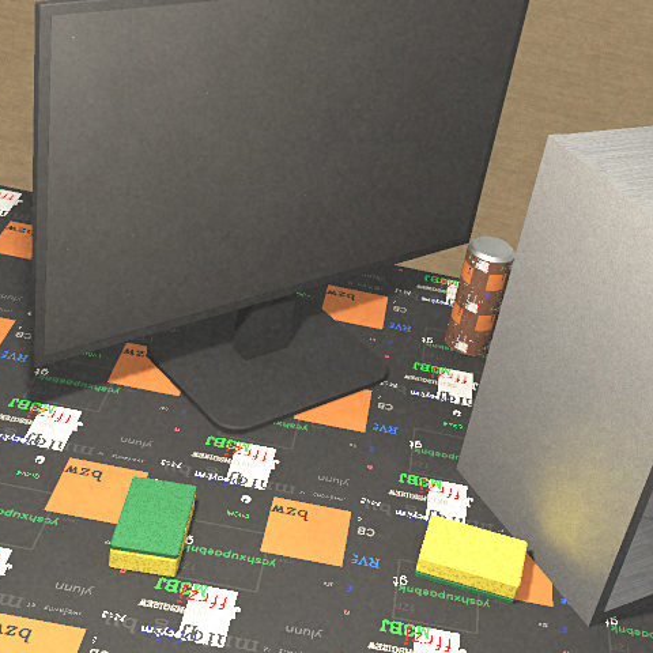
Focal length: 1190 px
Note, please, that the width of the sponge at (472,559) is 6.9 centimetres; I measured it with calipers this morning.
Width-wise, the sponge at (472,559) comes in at 6.9 centimetres.
